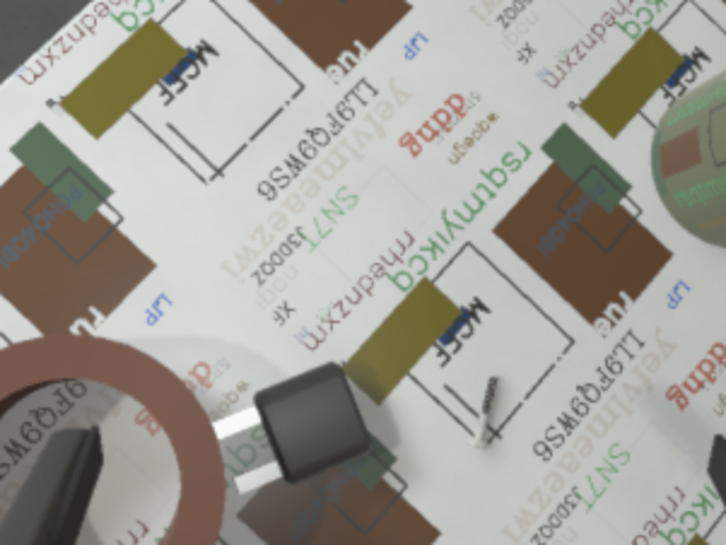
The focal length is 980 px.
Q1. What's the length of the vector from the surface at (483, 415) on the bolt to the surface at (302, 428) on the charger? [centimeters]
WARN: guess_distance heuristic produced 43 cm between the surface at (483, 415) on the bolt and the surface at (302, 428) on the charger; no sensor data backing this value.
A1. roughly 7.6 cm

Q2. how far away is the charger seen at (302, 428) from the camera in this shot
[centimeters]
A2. roughly 37 cm

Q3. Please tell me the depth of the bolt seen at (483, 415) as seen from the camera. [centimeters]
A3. roughly 39.7 cm

